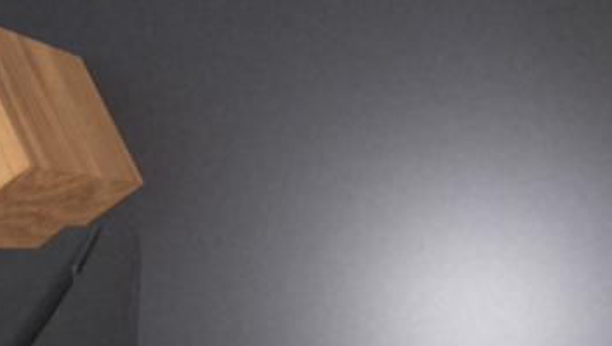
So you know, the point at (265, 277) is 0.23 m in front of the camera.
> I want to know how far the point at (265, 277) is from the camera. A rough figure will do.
0.23 m.
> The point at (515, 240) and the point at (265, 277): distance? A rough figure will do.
0.07 m.
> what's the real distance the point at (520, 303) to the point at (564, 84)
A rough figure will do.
0.06 m.
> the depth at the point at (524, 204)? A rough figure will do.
0.21 m.
